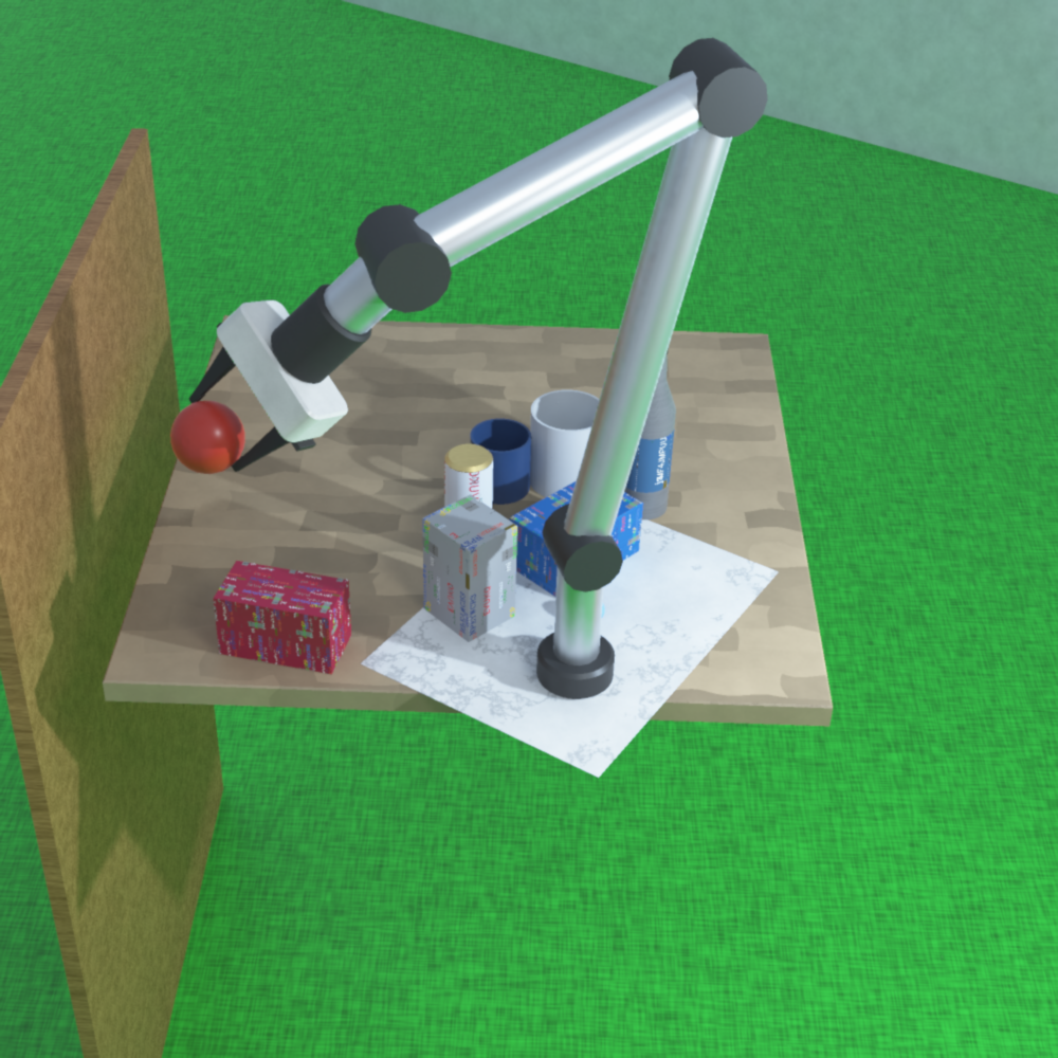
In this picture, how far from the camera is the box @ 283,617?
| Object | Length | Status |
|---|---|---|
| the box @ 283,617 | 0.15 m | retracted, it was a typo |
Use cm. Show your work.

Actual size ≈ 14.5 cm
Endpoints: (214, 605), (350, 628)
Size in the image = √((350 − 214)² + (628 − 605)²) = 138 px
Focal length ≈ 1700 px
Distance = focal length × actual size / size in the image = 1700 × 14.5 / 138 = 178.6 cm
